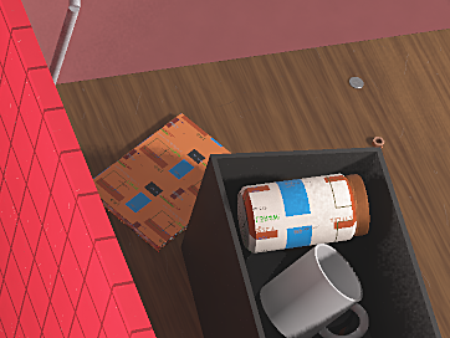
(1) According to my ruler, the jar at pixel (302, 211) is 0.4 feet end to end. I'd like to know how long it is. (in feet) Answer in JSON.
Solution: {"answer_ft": 0.4}
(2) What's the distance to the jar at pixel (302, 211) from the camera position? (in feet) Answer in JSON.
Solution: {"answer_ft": 8.3}
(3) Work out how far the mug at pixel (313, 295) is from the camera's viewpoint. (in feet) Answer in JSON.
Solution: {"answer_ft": 8.3}
